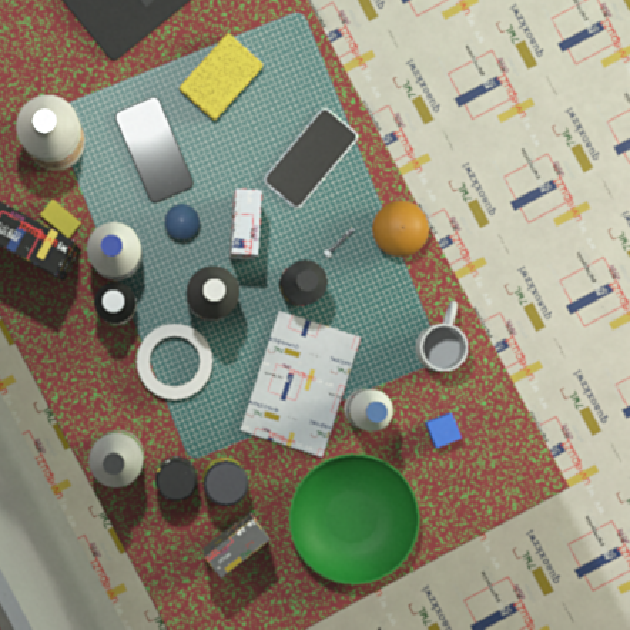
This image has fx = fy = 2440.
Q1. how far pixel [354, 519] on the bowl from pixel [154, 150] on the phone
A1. about 2.1 feet

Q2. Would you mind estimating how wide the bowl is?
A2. about 0.6 feet

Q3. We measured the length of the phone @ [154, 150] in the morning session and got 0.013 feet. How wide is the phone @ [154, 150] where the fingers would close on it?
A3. about 0.2 feet

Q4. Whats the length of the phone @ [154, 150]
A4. Roughly 0.5 feet. The 0.013 feet figure must have the wrong number or unit.

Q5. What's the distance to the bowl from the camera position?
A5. about 11.9 feet

